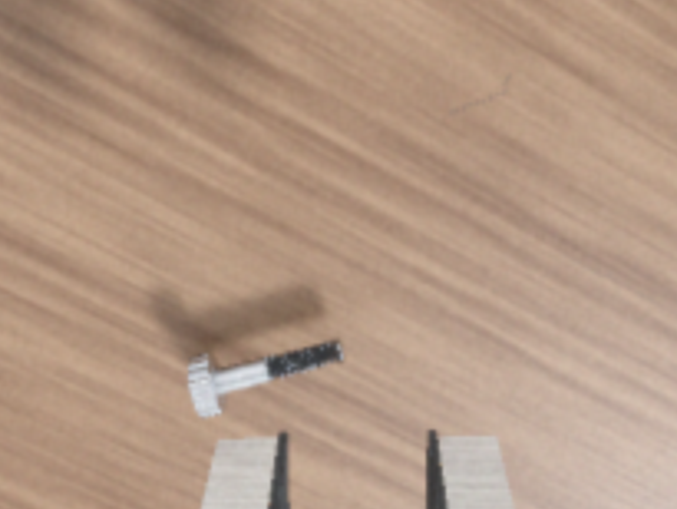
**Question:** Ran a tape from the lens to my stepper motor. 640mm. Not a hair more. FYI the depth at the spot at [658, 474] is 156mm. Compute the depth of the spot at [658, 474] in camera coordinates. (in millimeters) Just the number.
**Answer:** 156

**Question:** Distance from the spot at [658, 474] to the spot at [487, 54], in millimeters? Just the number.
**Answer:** 71

